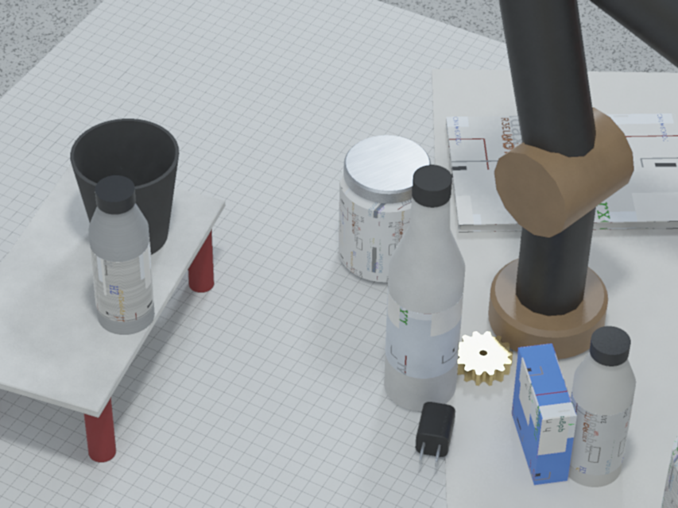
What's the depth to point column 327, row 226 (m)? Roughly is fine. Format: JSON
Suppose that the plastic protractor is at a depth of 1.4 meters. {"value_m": 1.8}
